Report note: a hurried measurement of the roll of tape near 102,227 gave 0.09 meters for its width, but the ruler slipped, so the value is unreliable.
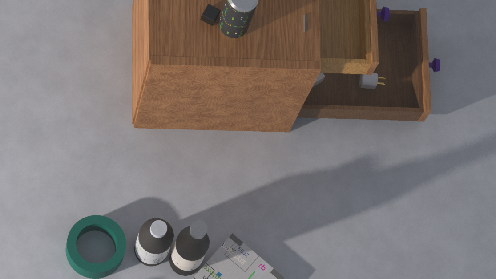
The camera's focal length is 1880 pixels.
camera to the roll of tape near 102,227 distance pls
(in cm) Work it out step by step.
Actual span: about 10.9 cm
Endpoints: (67, 238), (124, 254)
Apparent span = sqrt((124 - 67)^2 + (254 - 238)^2) = 59 px
Distance = focal length * actual span / apparent span = 1880 * 10.9 / 59 = 347.3 cm
